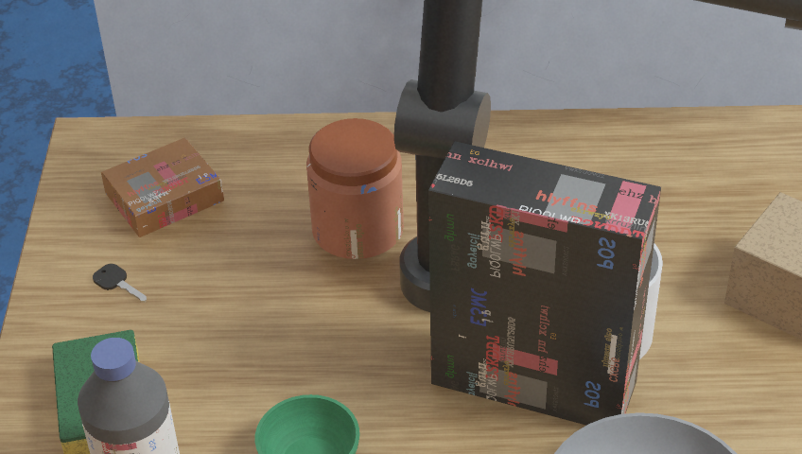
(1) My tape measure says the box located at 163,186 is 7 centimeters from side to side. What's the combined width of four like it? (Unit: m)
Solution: 0.28
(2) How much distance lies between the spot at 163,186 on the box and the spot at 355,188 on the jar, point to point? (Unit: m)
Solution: 0.15
